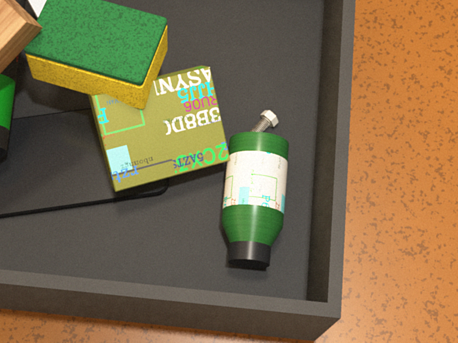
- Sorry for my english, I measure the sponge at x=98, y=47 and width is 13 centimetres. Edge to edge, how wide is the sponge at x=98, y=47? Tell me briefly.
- In reality, the sponge at x=98, y=47 is 13 centimetres wide.
